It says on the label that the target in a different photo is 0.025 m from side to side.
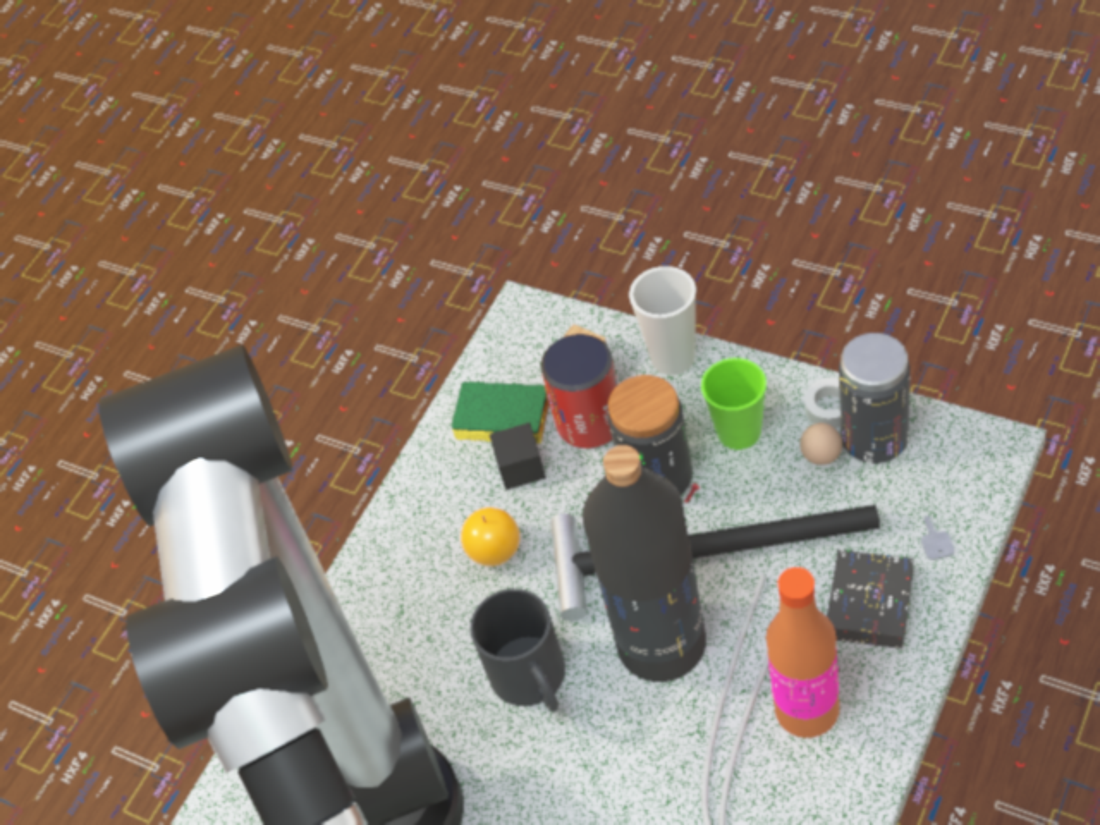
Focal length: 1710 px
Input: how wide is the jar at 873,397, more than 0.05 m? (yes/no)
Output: Yes
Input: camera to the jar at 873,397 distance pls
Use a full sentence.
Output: Measured from the camera, the jar at 873,397 is 1.64 m away.
